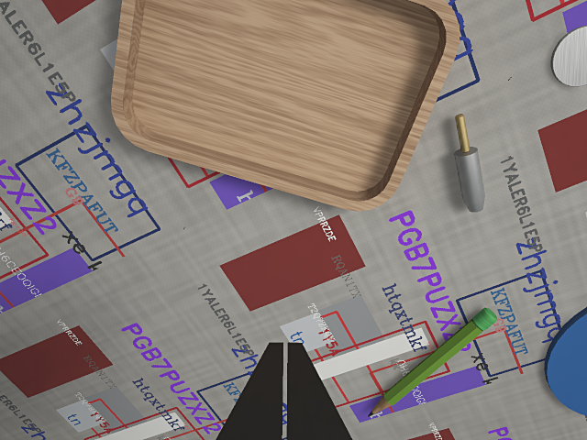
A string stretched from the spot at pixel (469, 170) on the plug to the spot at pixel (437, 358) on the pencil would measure 118 mm.
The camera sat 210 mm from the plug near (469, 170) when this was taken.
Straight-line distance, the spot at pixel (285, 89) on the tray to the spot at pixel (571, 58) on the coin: 122 mm.
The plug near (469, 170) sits 210 mm from the camera.
